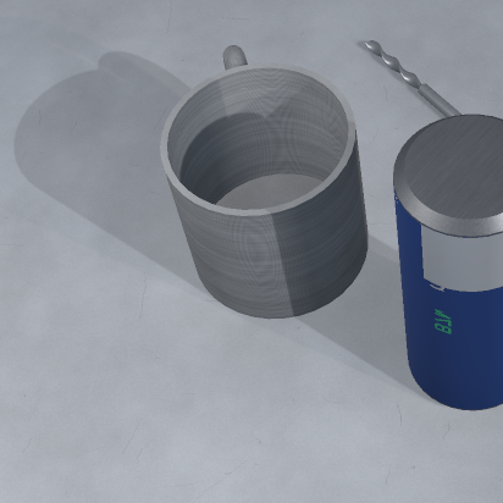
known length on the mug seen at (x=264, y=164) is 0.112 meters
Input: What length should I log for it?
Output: No need to estimate: it's 0.112 meters.
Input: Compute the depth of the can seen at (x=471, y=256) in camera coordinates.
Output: 0.426 meters from the camera.
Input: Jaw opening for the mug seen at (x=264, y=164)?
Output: 0.079 meters
